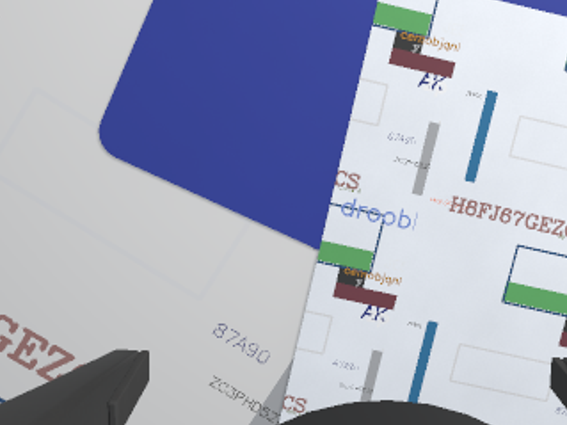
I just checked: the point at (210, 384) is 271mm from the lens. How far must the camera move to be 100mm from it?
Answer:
That would be 171mm.
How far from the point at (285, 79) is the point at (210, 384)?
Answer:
Straight line: 127mm.
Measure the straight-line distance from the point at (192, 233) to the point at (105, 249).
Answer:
Straight line: 35mm.
